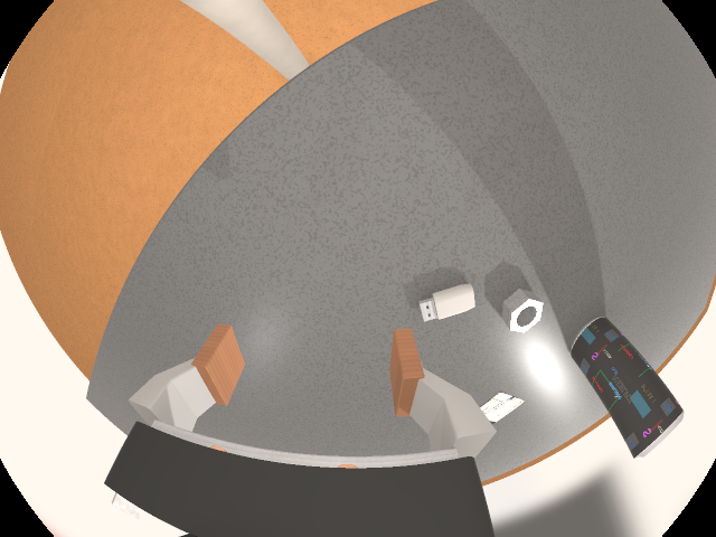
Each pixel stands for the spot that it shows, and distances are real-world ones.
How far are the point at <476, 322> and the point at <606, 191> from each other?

It's about 14.1 cm.

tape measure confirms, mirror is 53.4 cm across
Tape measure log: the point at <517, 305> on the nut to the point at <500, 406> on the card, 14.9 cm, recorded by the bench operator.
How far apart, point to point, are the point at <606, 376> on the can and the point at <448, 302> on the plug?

I get 16.2 cm.

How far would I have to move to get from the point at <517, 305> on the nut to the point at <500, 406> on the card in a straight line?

14.9 cm, as you mentioned.

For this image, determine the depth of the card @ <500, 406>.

That's 20.9 cm.

